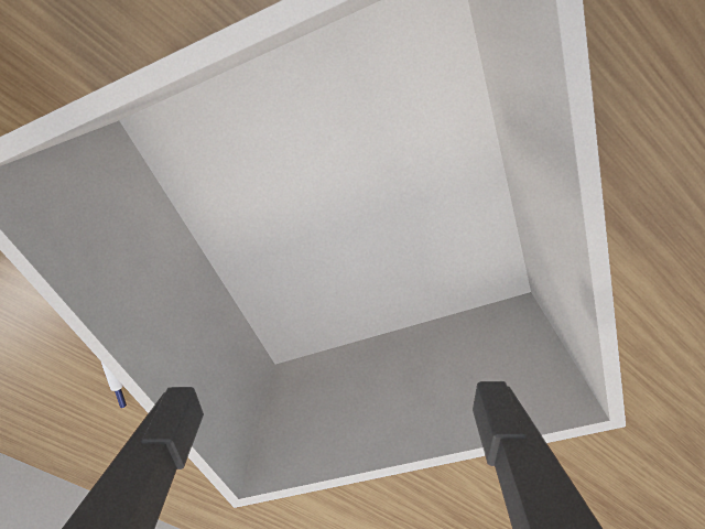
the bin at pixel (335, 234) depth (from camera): 20.5 cm
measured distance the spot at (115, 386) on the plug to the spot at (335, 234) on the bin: 17.4 cm
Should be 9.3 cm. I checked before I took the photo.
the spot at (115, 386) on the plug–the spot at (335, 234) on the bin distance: 9.3 cm
